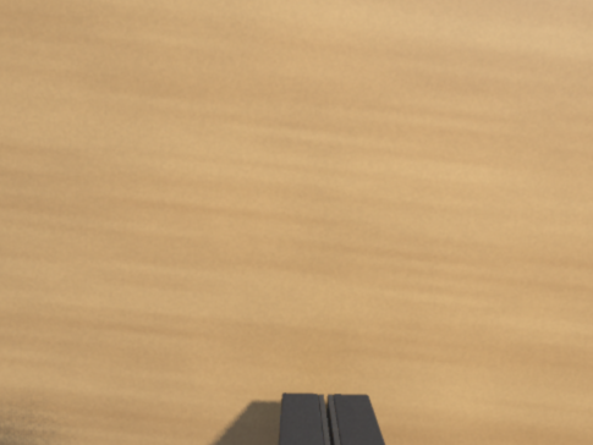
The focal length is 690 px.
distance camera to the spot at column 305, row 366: 0.128 m.
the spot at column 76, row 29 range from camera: 0.114 m.
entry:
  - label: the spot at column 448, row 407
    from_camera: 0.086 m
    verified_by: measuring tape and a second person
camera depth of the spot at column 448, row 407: 0.086 m.
